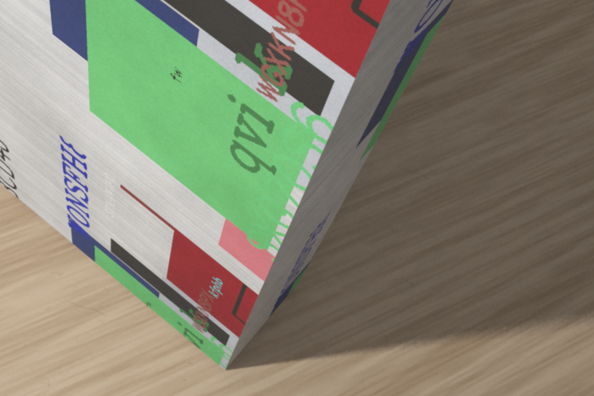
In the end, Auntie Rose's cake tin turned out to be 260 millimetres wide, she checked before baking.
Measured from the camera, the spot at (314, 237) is 329 millimetres away.
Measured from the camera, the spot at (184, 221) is 290 millimetres away.
